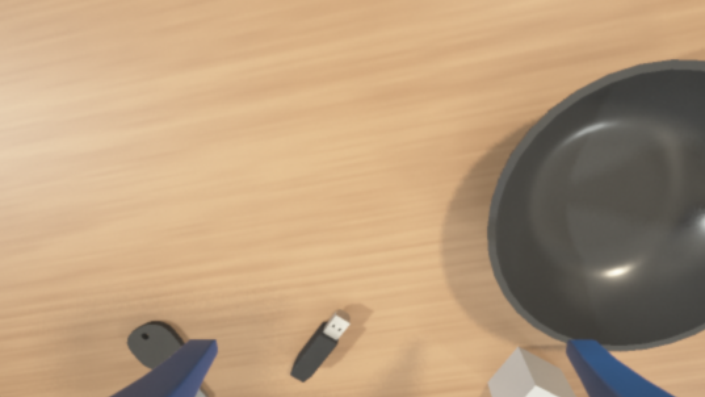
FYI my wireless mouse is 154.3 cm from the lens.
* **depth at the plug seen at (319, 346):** 19.8 cm.
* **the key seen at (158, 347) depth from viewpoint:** 21.7 cm.
